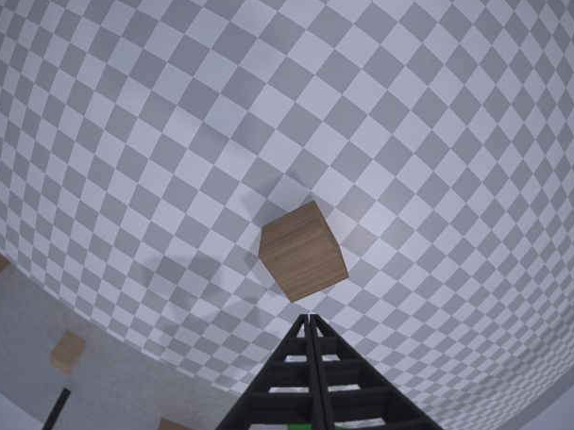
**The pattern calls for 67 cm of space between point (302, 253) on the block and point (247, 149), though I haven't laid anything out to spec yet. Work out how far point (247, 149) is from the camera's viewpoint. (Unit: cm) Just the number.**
18.8

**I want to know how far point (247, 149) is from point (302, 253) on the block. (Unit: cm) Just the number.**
7.5

